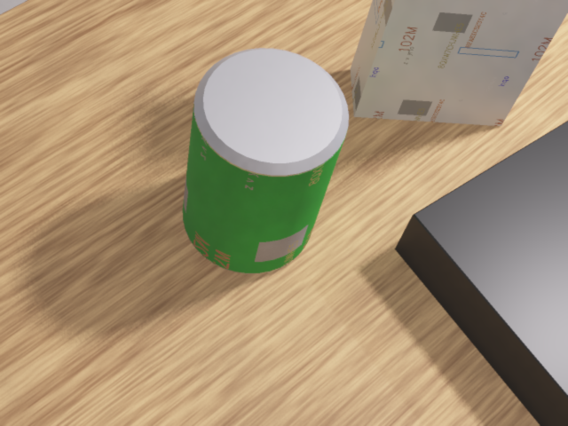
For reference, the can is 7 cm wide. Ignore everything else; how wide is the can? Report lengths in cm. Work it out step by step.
True size = 7.0 cm (from the question)
There's nothing to calculate: the width is 7.0 cm.
